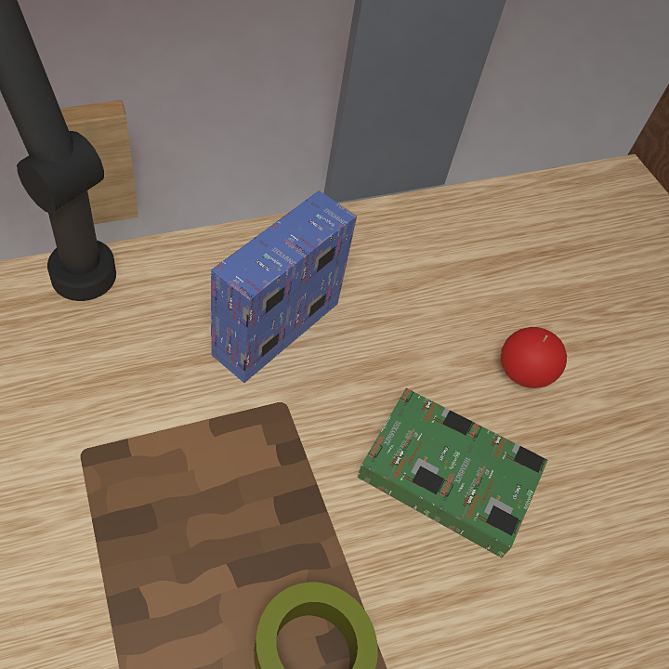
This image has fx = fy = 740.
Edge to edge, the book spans 17.2 cm.
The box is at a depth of 81.3 cm.
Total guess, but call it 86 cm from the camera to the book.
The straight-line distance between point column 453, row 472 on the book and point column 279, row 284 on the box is 28.2 cm.
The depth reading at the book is 81.6 cm.
